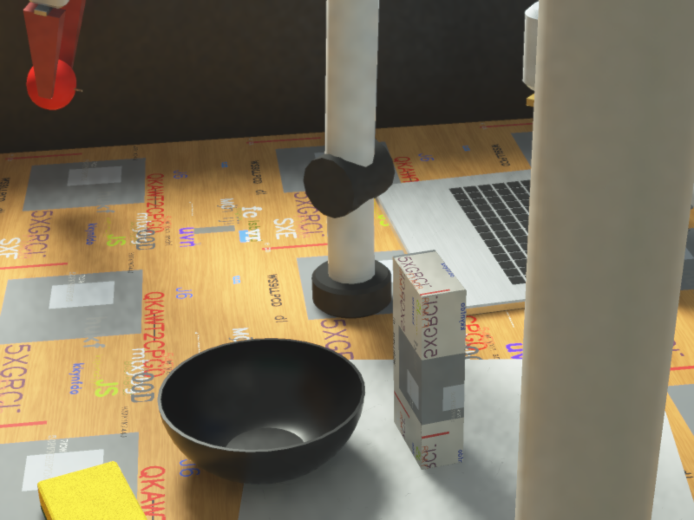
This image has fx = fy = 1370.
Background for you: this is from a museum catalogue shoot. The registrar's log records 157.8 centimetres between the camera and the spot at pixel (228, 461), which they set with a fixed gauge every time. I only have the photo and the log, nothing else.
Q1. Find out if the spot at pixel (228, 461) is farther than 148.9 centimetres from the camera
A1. Yes

